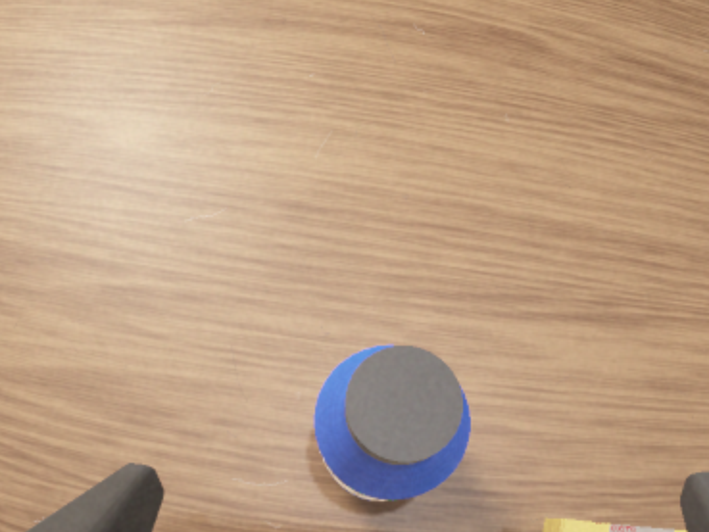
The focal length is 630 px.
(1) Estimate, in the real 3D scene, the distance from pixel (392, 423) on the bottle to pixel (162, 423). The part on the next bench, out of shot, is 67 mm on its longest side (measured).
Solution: 149 mm.
